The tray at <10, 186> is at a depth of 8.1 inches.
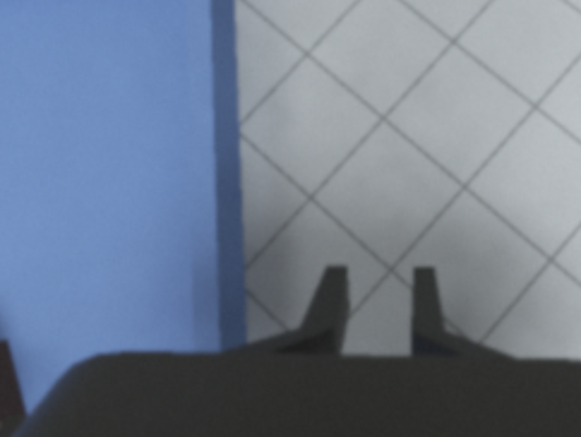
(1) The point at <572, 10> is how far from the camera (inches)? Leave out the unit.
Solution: 6.4
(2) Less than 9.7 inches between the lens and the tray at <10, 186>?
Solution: yes
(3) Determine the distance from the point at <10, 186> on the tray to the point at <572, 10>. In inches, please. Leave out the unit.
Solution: 7.5
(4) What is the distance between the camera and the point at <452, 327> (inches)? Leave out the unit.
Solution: 6.3
